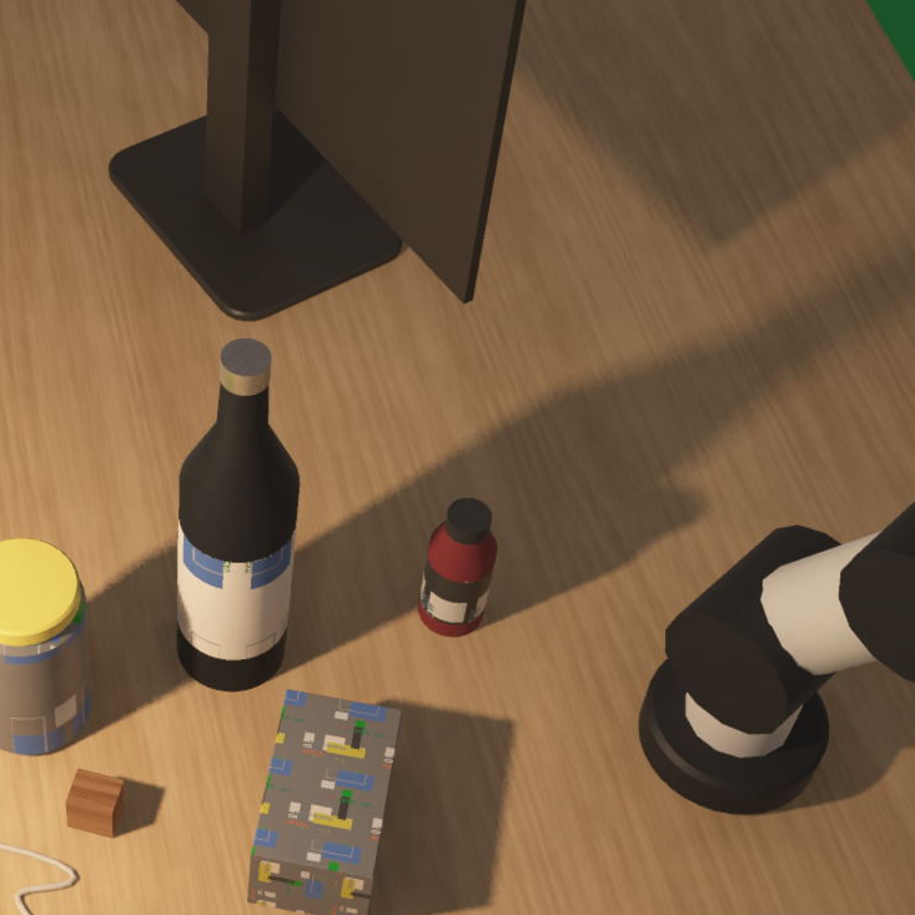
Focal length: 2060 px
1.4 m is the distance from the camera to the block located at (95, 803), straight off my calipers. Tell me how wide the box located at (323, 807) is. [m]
0.08 m
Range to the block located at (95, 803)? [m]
1.4 m
